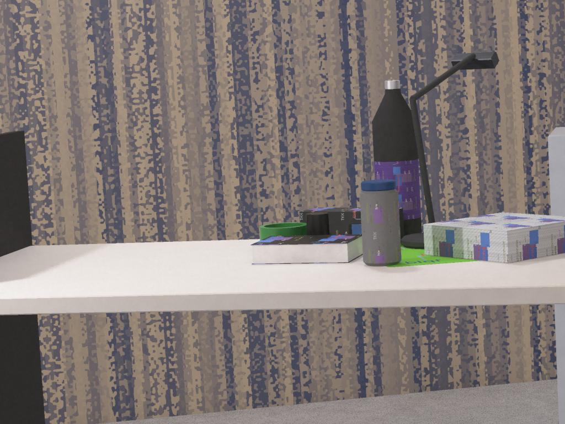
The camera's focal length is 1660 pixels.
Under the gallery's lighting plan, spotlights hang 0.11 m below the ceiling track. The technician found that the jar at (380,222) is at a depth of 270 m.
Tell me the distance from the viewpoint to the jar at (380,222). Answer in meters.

About 2.89 m, going by the photo. Is 270 m a typo?

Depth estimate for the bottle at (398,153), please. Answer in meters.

~3.23 m

